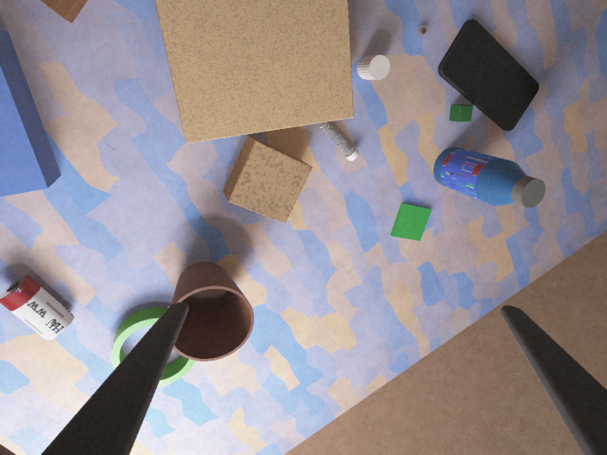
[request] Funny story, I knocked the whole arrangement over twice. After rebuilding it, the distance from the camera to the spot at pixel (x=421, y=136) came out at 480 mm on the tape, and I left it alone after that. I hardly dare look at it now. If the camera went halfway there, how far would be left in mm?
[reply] 240 mm
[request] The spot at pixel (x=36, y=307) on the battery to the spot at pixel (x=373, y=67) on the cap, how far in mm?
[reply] 405 mm
